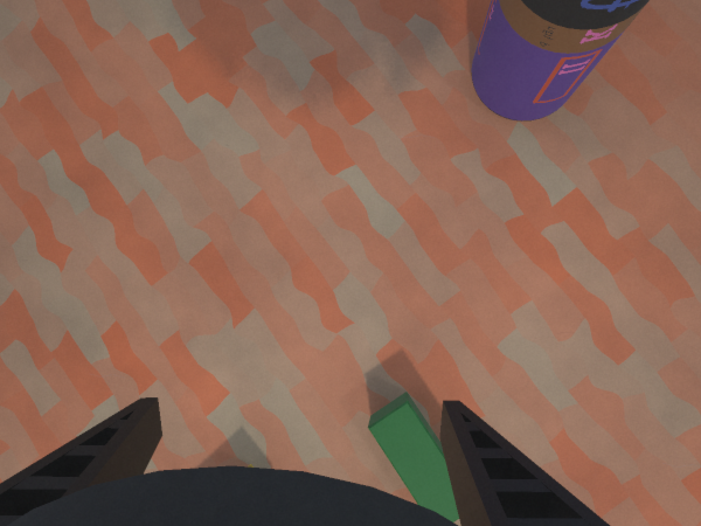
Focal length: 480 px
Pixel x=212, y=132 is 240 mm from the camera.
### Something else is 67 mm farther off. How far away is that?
It works out to 307 mm.

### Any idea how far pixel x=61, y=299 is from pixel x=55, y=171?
I get 65 mm.

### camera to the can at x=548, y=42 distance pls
159 mm.

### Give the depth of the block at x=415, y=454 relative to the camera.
Depth: 195 mm.

